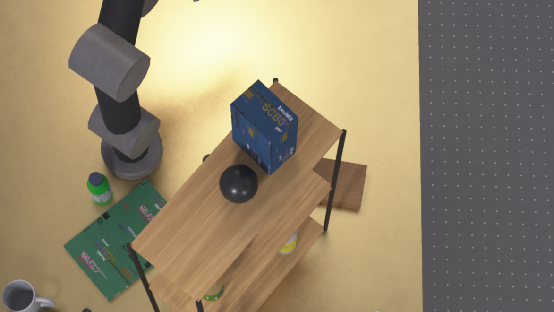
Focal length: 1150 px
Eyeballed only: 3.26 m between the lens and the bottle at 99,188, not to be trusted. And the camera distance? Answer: approx. 2.53 m
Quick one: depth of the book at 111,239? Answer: approx. 2.57 m
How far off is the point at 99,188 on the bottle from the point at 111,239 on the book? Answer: approx. 0.13 m
